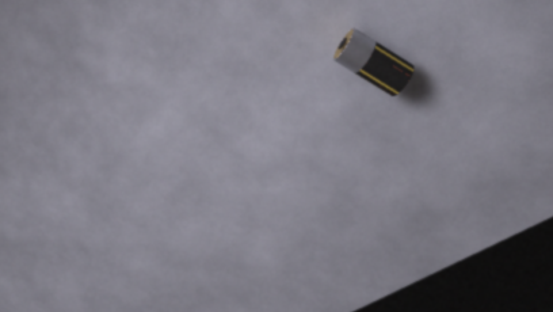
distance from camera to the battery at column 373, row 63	0.369 m
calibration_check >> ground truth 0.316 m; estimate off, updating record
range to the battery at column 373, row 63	0.316 m
